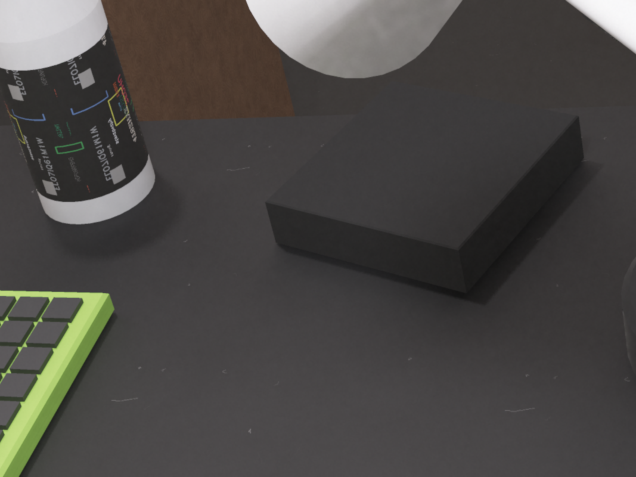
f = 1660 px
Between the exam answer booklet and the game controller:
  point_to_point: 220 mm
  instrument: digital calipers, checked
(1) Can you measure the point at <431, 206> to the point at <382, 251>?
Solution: around 33 mm
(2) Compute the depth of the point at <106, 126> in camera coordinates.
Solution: around 884 mm
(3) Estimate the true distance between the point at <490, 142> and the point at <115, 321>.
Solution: around 211 mm
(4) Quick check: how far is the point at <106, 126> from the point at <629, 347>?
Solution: around 317 mm
